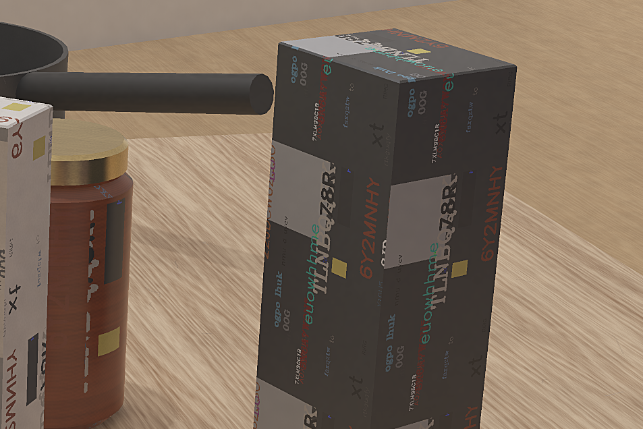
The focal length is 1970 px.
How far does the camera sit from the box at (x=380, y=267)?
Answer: 794 mm
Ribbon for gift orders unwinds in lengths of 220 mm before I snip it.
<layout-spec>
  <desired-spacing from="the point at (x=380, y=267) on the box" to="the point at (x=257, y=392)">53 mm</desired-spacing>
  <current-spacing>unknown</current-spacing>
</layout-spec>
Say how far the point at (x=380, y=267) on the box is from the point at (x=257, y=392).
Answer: 107 mm
